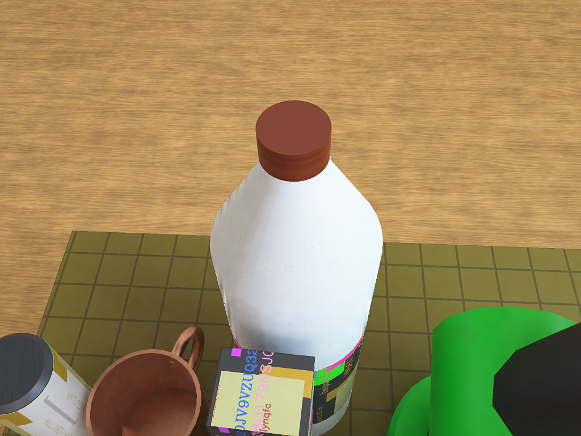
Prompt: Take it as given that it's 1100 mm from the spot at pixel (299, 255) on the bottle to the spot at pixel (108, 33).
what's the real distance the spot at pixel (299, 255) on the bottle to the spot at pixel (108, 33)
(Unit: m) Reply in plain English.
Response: Using the given value, 1.1 m.

